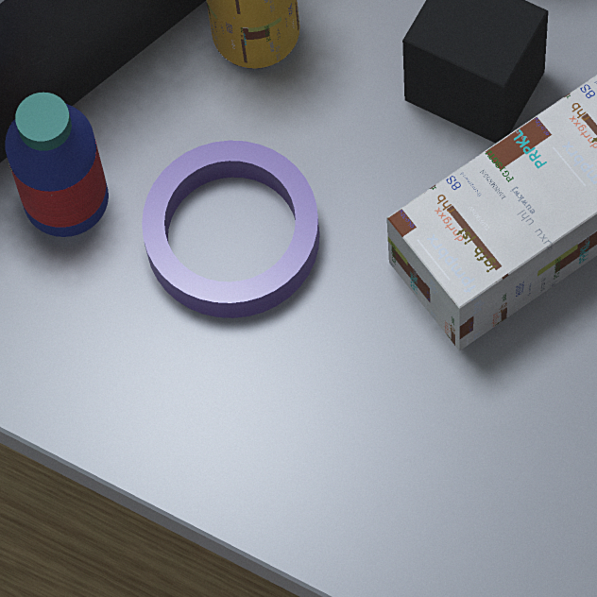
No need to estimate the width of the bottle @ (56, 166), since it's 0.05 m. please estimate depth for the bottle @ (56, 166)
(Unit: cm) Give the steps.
True size: about 5.0 cm, as given
Opposite edges: (13, 176), (99, 152)
Size in pixels = sqrt((99 - 13)^2 + (176 - 152)^2) = 89 px
Focal length: about 3110 px
Distance from the camera = focal length * true size / size in pixels = 3110 * 5.0 / 89 = 174.7 cm
